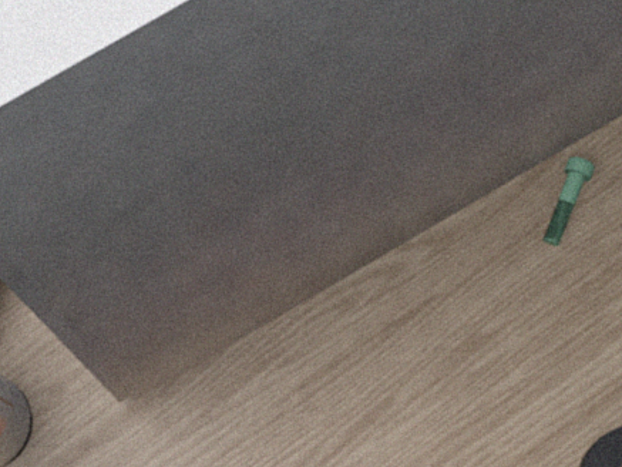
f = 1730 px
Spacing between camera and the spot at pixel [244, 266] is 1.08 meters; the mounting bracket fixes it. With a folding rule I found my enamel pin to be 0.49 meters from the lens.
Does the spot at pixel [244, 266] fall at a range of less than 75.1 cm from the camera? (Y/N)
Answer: N.
